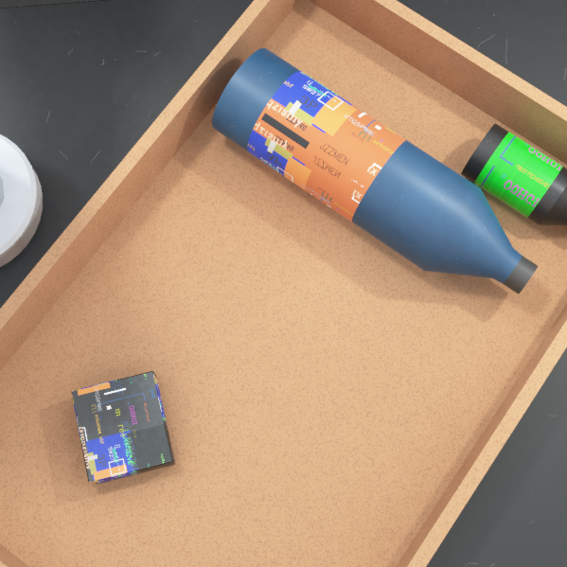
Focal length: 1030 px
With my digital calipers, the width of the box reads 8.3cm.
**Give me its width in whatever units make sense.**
8.3cm

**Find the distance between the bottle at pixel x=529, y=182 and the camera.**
roughly 105.3cm

